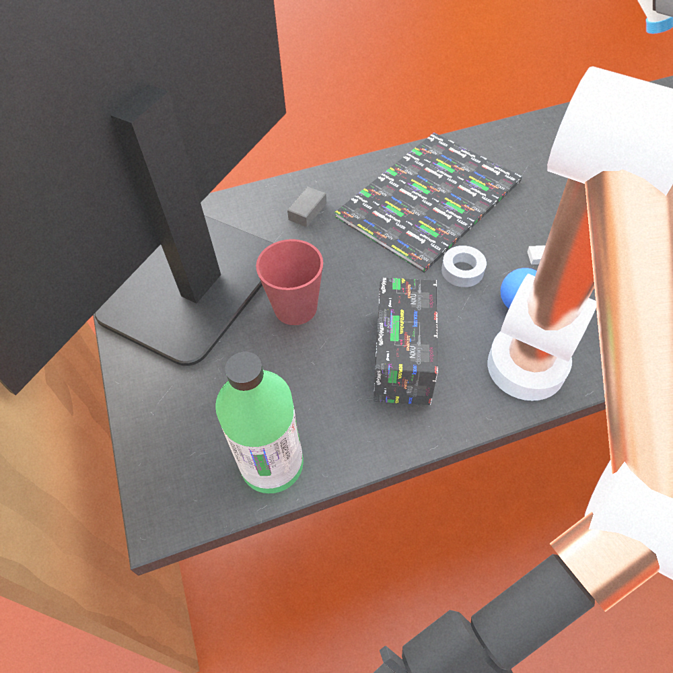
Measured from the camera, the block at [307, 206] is 845 mm away.
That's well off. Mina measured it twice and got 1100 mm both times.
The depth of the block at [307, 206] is 1100 mm.
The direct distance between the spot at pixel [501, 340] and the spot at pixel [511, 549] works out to 879 mm.
